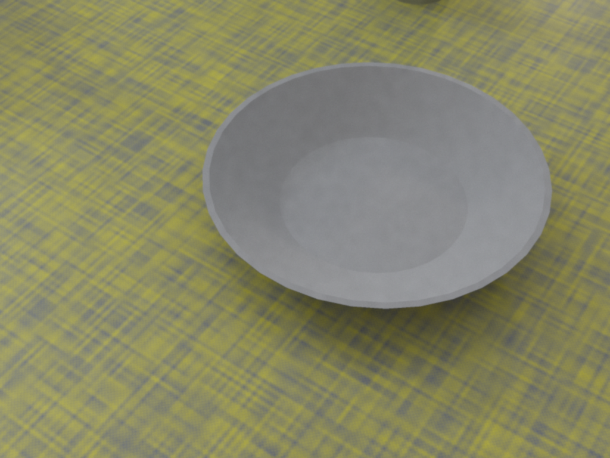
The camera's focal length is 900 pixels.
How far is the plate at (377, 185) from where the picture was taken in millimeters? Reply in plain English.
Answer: Relative to the camera, the plate at (377, 185) sits at a depth of 424 mm.
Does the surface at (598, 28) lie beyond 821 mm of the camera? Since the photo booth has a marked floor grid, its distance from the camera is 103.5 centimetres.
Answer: Yep.
